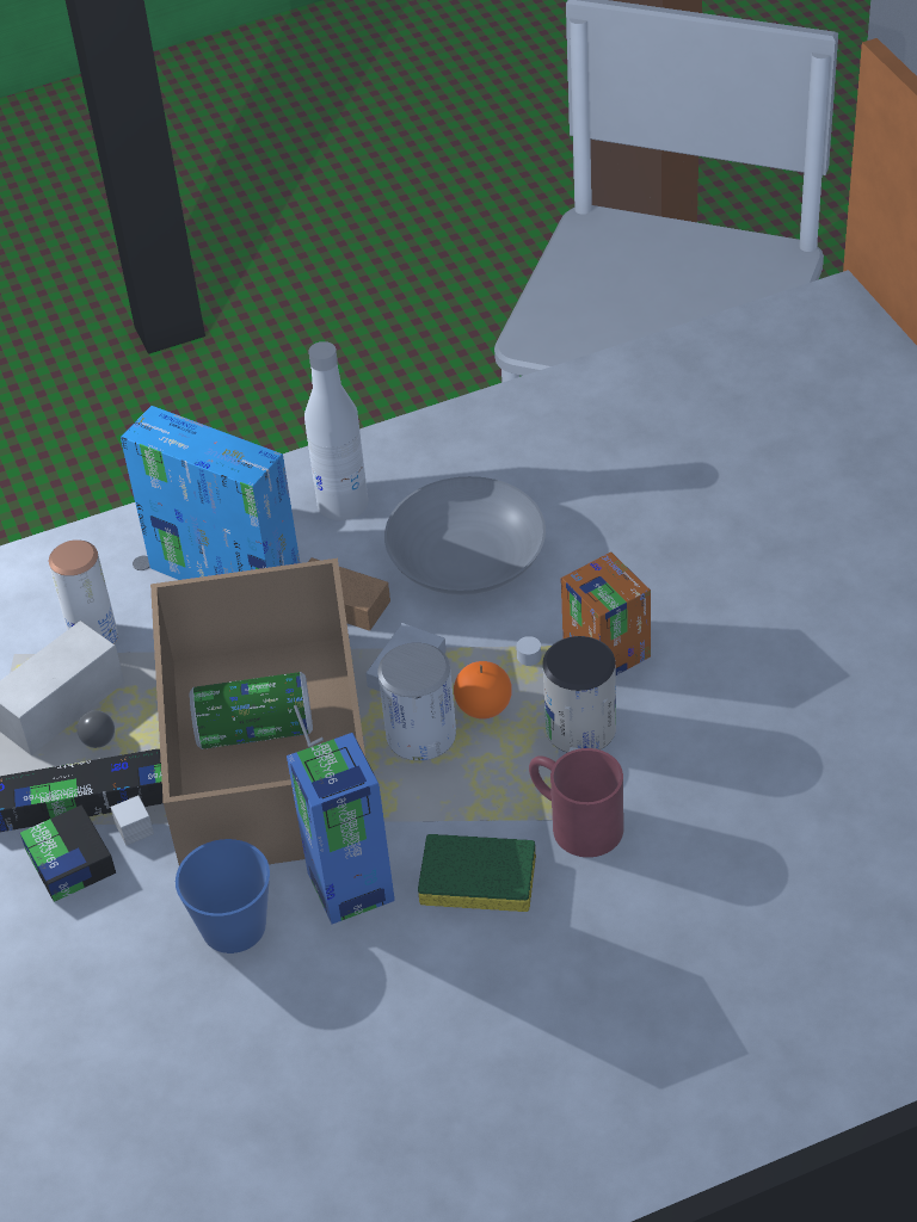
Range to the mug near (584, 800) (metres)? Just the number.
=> 2.29
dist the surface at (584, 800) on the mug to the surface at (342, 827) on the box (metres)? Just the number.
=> 0.3
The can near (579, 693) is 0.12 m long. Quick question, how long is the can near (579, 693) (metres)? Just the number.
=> 0.12
